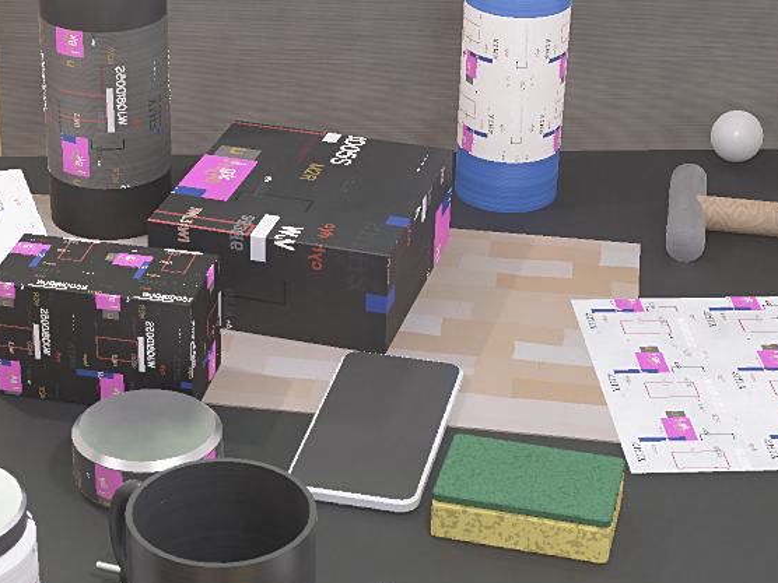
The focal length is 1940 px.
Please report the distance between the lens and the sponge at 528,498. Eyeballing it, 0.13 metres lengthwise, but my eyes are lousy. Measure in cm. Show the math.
Actual span ≈ 9.9 cm
Endpoints: (435, 482), (618, 512)
Apparent span = √((618 − 435)² + (512 − 482)²) = 185 px
Distance from the camera = focal length × actual span / apparent span = 1940 × 9.9 / 185 = 103.8 cm
